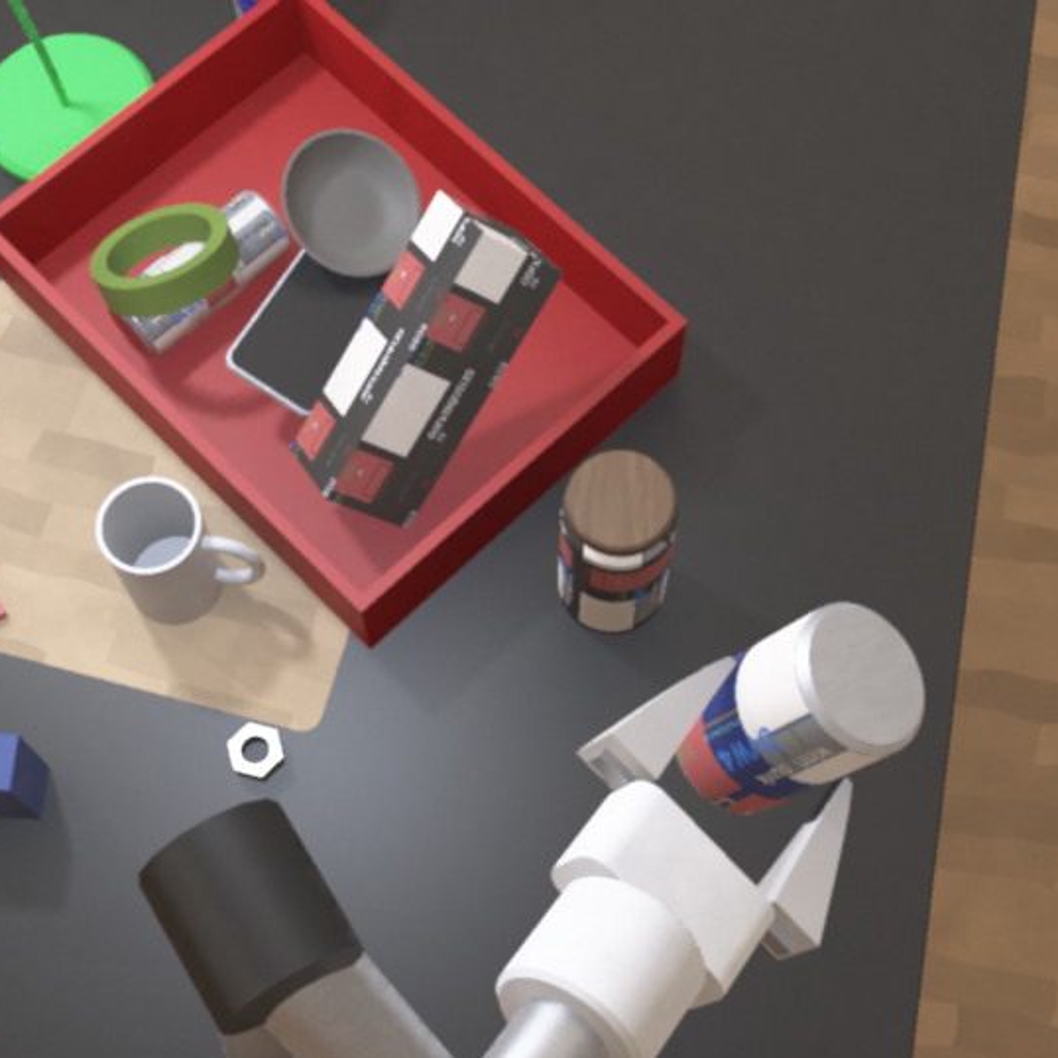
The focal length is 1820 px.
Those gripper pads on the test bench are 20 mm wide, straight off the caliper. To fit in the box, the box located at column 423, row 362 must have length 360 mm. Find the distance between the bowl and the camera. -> Approximately 1285 mm.
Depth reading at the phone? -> Approximately 1255 mm.
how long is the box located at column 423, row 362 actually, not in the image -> Approximately 206 mm.
